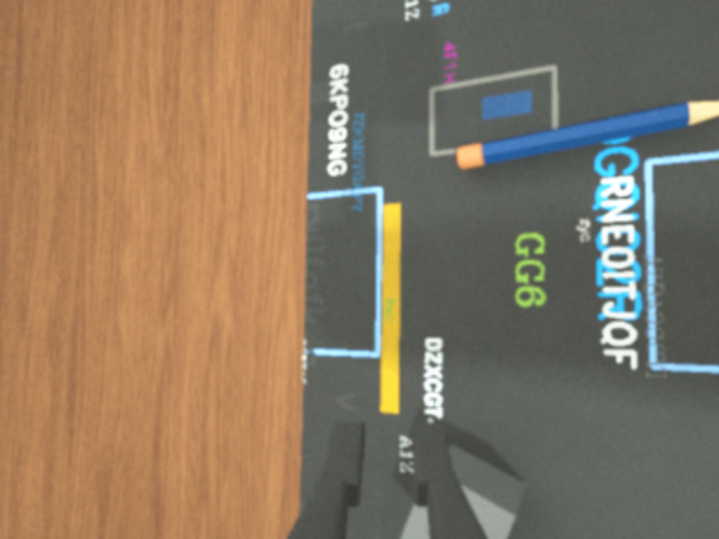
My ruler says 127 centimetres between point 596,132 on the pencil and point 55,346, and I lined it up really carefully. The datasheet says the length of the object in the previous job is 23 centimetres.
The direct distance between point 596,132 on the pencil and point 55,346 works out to 127 centimetres.
